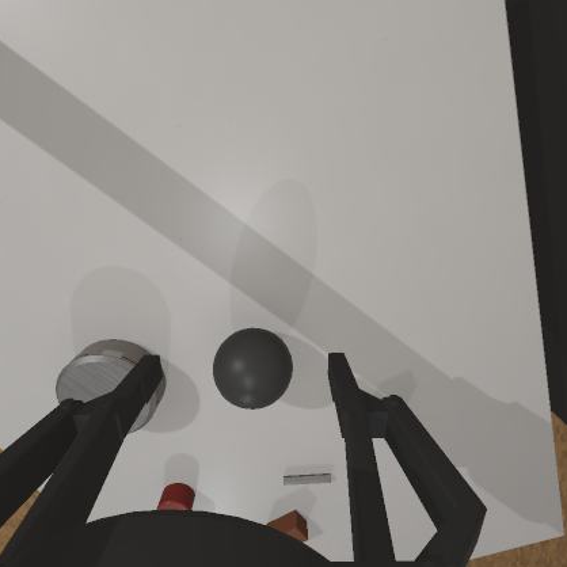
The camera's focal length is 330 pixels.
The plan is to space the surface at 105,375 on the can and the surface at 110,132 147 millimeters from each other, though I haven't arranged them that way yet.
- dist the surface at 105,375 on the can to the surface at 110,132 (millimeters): 191
